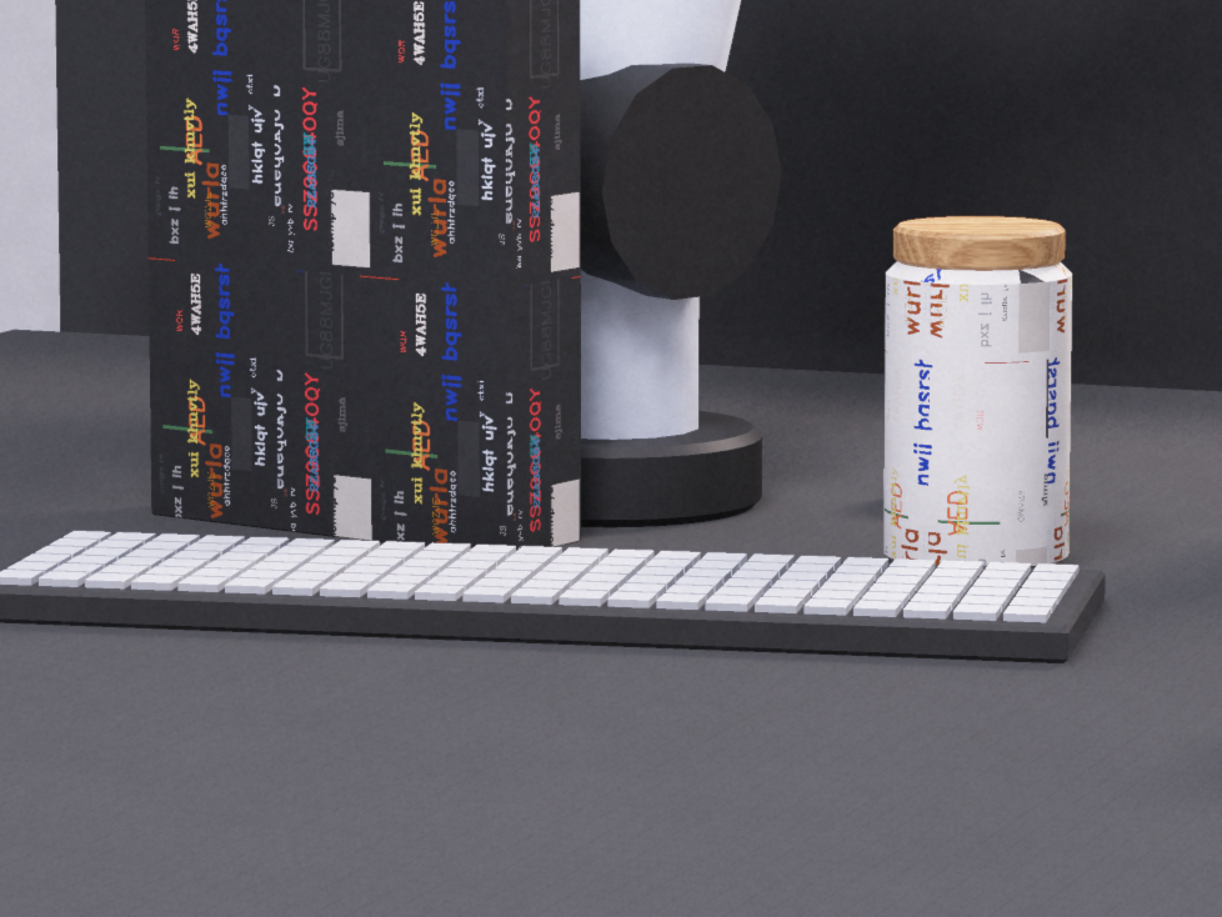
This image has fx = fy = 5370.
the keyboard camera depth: 2.06 m
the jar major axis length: 0.14 m
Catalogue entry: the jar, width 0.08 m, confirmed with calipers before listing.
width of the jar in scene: 0.08 m
